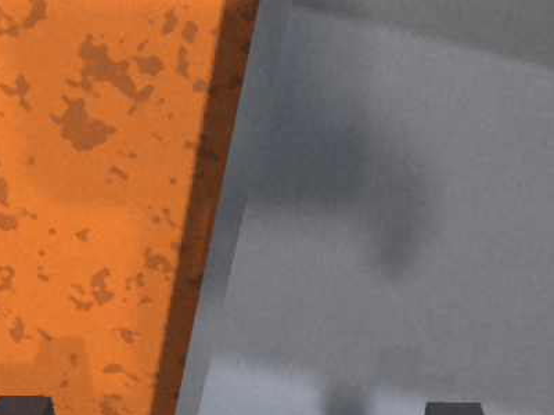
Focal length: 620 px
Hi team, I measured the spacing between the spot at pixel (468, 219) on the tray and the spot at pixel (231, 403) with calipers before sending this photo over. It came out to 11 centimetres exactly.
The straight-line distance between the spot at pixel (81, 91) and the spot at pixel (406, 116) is 9.6 centimetres.
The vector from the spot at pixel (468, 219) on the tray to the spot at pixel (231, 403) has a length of 11 centimetres.
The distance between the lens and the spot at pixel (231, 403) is 23 centimetres.
